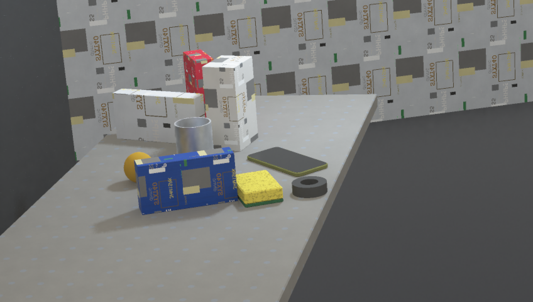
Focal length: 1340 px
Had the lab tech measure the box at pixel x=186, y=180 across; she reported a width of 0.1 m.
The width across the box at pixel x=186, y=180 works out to 0.1 m.
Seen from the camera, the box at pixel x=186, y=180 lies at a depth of 2.42 m.
